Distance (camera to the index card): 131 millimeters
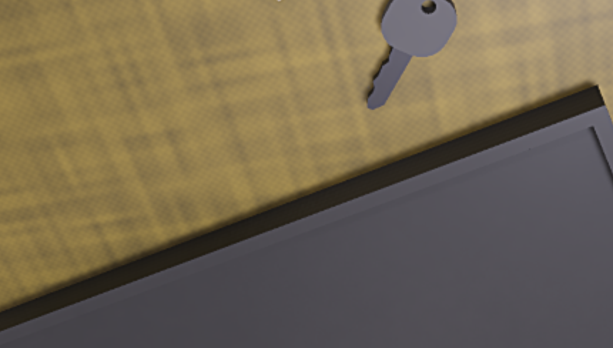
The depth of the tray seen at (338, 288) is 296 millimeters.
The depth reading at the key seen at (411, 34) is 238 millimeters.
